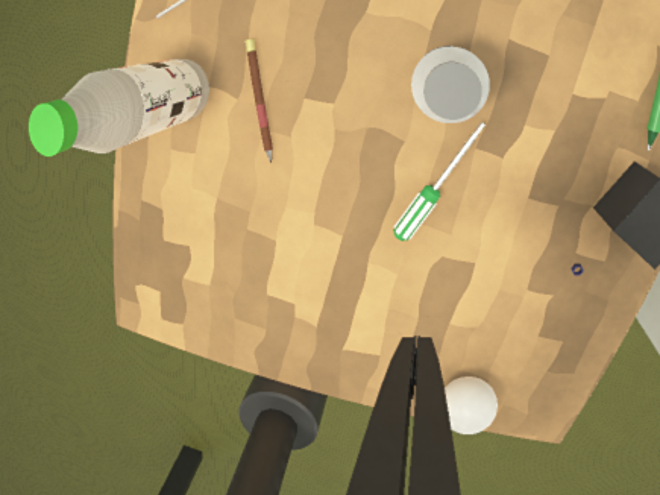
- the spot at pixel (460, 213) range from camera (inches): 15.1
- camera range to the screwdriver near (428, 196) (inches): 14.5
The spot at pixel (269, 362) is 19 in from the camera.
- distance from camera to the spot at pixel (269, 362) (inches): 19
